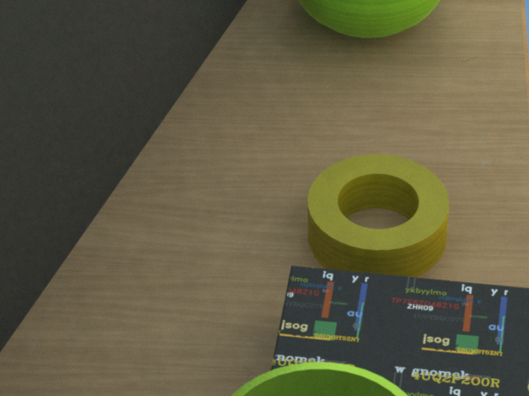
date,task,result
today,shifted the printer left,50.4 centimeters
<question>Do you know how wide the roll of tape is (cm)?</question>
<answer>~5.5 centimeters</answer>
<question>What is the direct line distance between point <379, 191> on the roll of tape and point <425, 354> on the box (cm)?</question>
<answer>~10.9 centimeters</answer>
